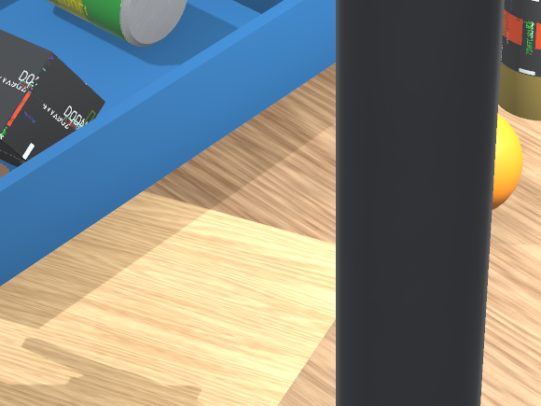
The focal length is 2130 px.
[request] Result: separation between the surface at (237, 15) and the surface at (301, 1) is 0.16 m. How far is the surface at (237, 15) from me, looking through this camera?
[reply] That's 2.12 m.
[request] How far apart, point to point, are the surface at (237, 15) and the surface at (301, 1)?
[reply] Using the given value, 0.16 m.
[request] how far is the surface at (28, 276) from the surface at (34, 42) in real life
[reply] I get 0.35 m.
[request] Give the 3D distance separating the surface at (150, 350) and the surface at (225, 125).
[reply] Straight line: 0.3 m.
